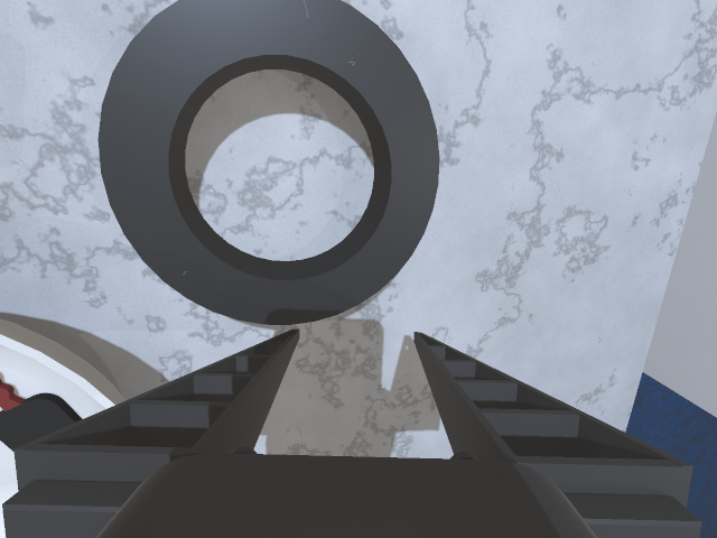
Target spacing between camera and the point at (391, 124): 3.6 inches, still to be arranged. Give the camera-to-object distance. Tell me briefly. Somewhere near 4.9 inches.
